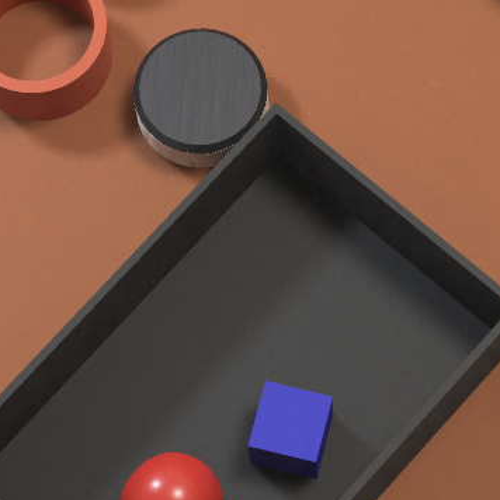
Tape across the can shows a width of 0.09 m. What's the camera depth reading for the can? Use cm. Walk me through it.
True span = 9.0 cm (your figure)
Opposite edges: (149, 144), (243, 43)
Span in the image = sqrt((243 - 149)^2 + (144 - 43)^2) = 138 px
Focal length: about 2800 px
Depth = focal length * true span / span in the image = 2800 * 9.0 / 138 = 182.6 cm
